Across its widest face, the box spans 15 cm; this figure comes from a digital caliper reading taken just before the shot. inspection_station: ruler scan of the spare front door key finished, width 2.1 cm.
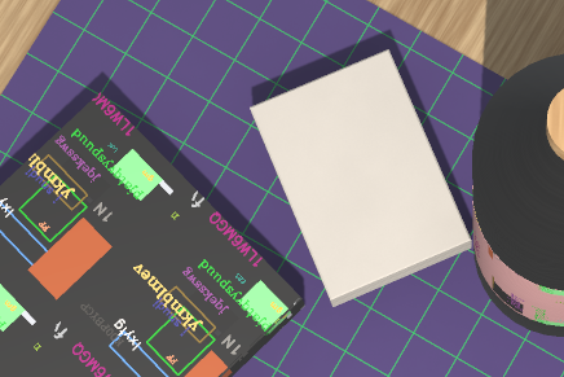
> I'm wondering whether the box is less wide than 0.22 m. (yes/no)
yes
